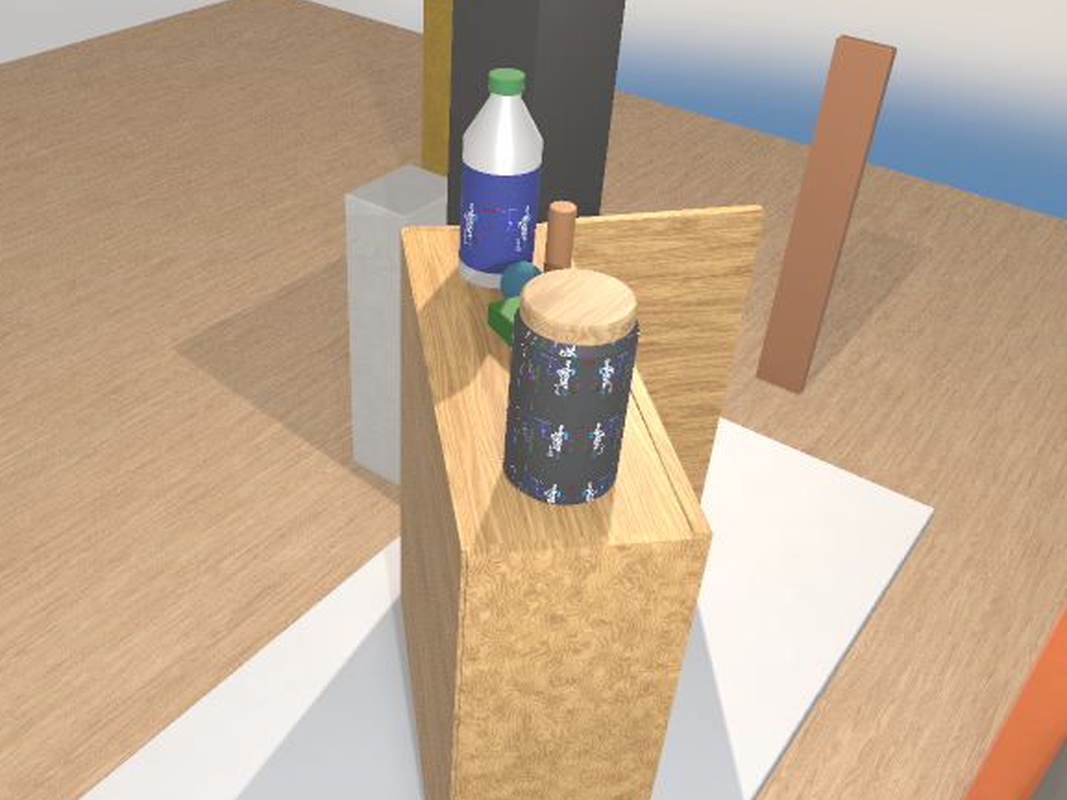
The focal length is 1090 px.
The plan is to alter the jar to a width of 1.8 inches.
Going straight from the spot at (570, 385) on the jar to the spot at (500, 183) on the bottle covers 12.1 inches.
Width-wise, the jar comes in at 3.1 inches.
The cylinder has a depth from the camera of 38.4 inches.
